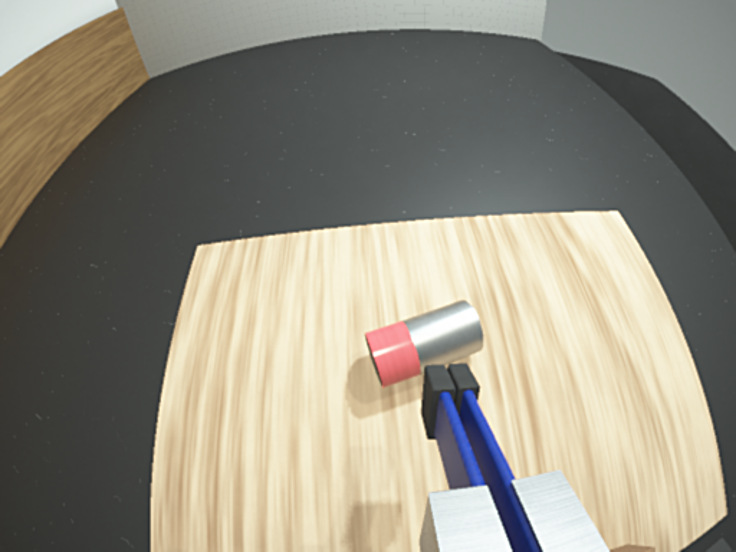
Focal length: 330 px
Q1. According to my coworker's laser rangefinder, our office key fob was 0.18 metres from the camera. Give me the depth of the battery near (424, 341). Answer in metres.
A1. Approx. 0.167 metres

